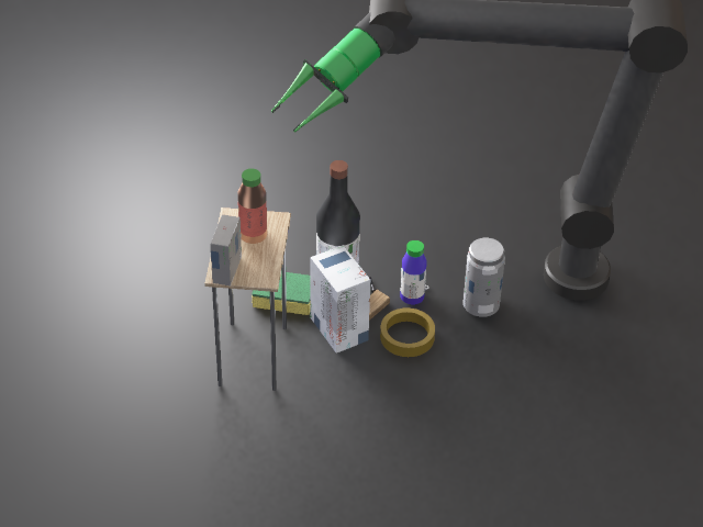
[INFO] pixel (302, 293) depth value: 2.87 metres
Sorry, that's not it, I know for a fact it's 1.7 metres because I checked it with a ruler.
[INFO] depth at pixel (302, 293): 1.7 metres
